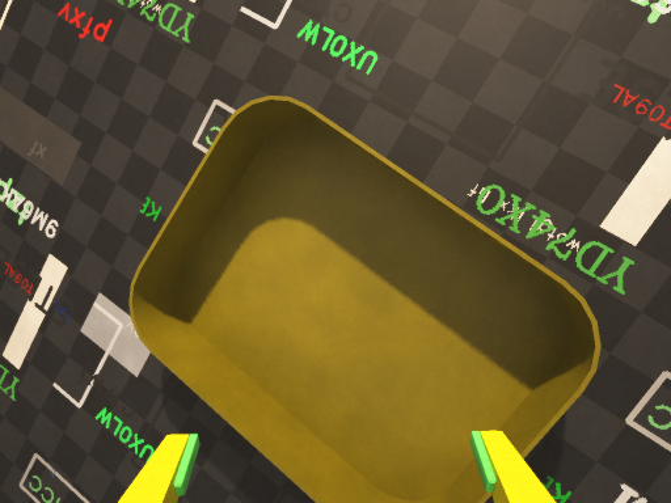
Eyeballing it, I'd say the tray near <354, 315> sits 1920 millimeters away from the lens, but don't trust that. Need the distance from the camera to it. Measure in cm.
25.4 centimetres
